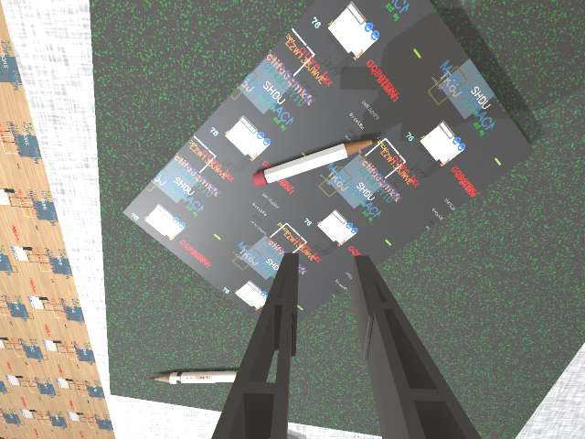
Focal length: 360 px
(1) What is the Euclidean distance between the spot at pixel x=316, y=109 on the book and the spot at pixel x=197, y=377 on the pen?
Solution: 10.7 inches
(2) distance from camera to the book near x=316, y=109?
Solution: 8.9 inches
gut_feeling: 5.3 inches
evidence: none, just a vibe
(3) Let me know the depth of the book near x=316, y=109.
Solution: 8.9 inches
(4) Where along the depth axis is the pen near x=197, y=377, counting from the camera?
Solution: 13.5 inches
